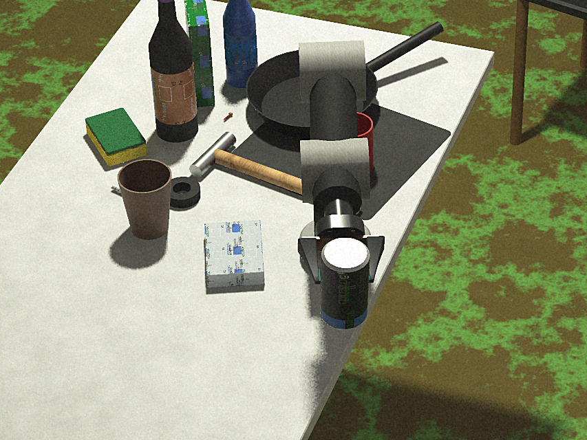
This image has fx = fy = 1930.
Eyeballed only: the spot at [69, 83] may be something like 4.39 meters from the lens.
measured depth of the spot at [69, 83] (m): 5.03
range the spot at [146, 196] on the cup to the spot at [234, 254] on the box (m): 0.17
